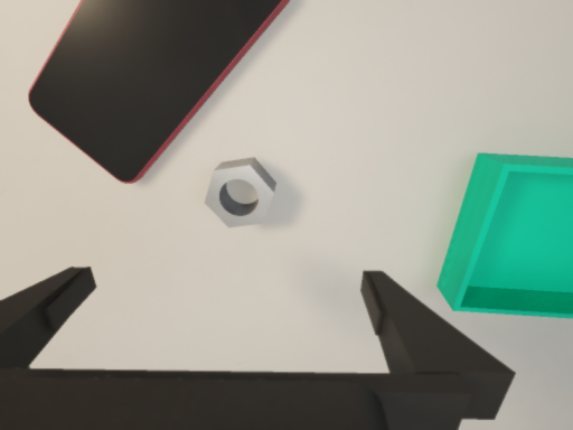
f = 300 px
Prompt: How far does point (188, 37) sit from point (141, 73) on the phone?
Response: 3.4 cm

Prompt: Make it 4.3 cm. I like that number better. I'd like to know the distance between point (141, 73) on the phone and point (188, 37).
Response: 3.4 cm

